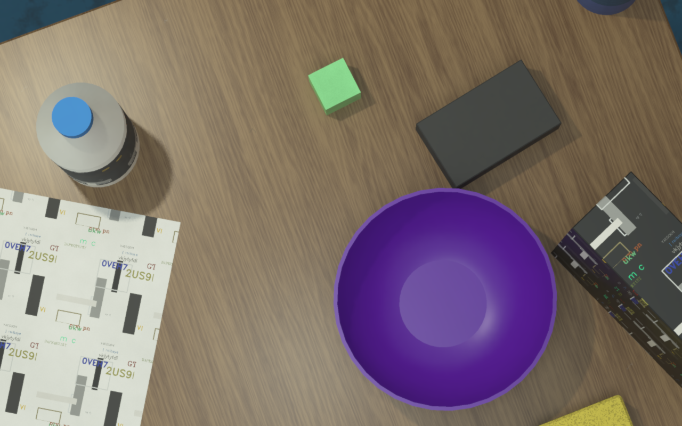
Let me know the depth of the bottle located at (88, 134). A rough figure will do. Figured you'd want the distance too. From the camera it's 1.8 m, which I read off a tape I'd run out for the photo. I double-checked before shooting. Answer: 1.8 m
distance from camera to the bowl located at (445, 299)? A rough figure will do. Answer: 1.9 m
